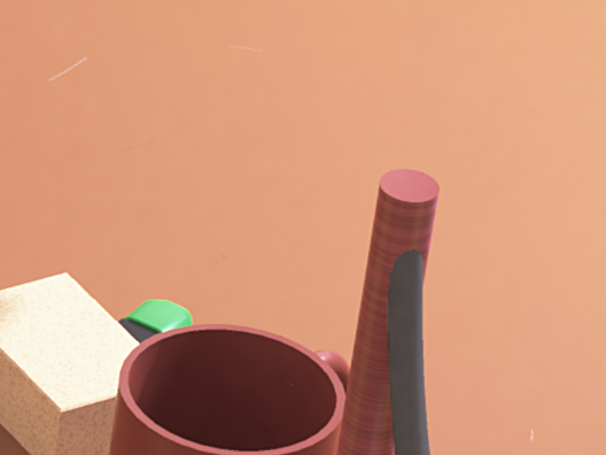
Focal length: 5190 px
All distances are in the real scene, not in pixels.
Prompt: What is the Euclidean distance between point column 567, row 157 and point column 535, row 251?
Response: About 0.07 meters.

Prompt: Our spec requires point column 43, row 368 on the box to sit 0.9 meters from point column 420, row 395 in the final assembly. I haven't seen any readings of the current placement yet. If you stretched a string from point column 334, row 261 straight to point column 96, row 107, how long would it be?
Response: About 0.13 meters.

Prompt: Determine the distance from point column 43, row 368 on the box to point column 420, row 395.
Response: About 0.29 meters.

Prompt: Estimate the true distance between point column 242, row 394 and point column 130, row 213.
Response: About 0.22 meters.

